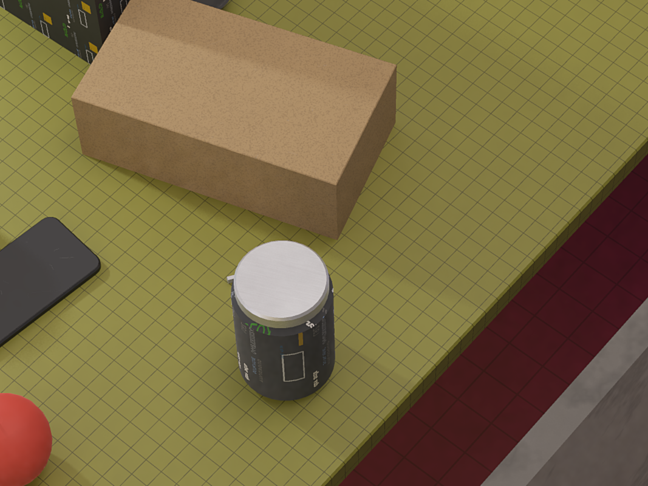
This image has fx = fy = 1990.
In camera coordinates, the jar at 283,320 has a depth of 5 feet.
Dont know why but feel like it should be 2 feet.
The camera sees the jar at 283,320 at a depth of 5 feet.
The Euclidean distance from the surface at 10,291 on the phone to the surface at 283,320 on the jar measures 1 foot.
